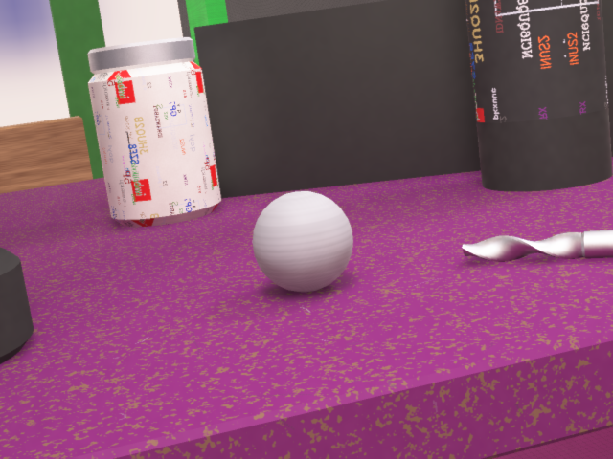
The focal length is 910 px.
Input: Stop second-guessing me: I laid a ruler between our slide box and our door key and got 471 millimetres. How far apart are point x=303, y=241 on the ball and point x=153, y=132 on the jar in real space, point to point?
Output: 236 millimetres
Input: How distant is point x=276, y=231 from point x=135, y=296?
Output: 83 millimetres
